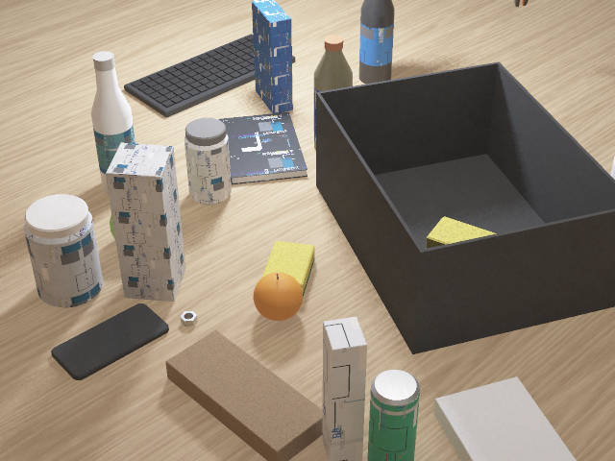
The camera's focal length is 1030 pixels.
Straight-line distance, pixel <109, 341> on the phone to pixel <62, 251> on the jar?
13.2 centimetres.
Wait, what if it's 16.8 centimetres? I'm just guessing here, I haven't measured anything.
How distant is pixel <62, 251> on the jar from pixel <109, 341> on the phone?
13.2 centimetres.
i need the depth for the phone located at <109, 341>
134.1 centimetres.
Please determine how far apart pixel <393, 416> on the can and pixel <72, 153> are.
84.7 centimetres.
